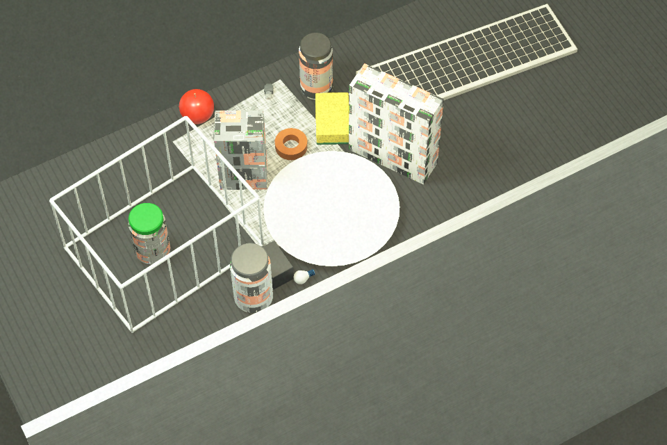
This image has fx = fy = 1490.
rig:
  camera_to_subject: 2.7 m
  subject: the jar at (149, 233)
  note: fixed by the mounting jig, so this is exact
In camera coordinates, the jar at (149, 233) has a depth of 2.7 m.
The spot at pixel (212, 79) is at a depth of 3.8 m.
